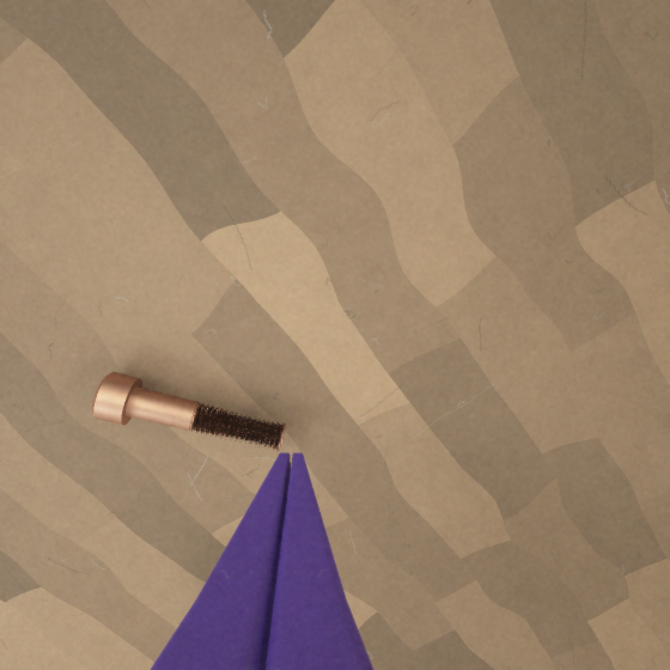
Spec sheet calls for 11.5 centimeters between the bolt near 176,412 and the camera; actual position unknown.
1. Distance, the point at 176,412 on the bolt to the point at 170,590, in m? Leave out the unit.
0.117
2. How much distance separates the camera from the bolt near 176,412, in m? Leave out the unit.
0.159
